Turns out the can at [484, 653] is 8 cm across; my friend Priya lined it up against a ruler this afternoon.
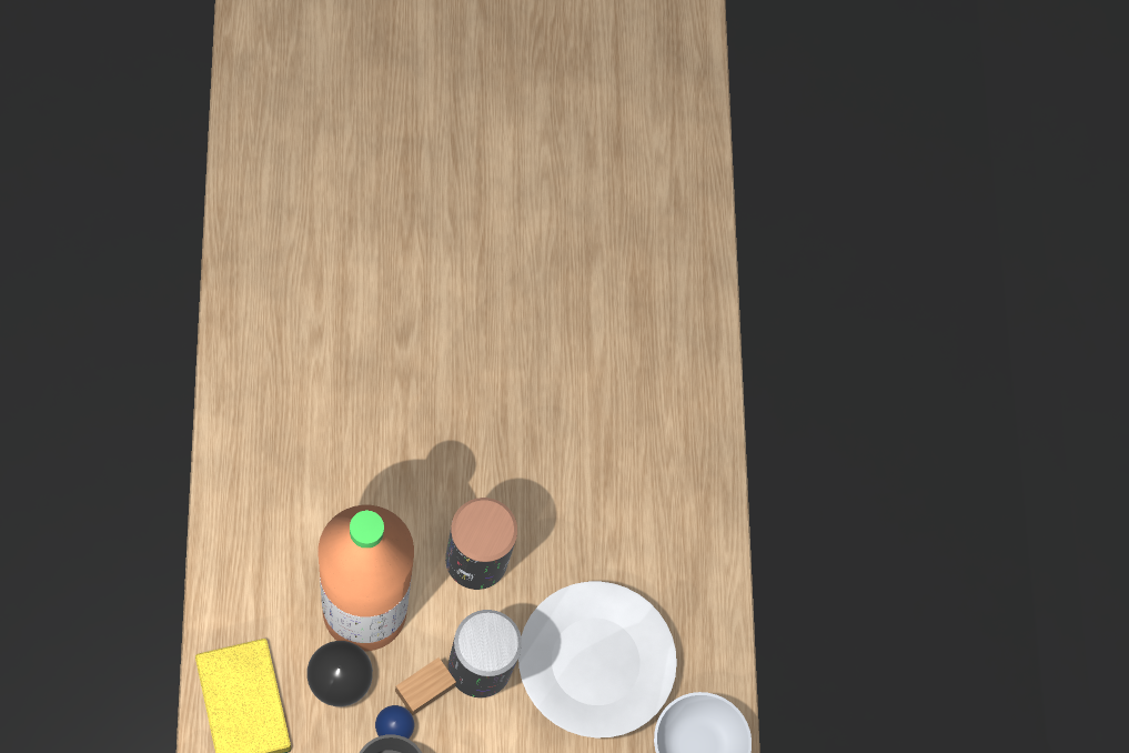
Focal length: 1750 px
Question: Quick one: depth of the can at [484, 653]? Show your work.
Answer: Physical size = 8.0 cm (your figure)
Edges: (453, 643), (515, 664)
Apparent size = sqrt((515 - 453)^2 + (664 - 643)^2) = 65 px
Distance from the camera = focal length * physical size / apparent size = 1750 * 8.0 / 65 = 215.4 cm
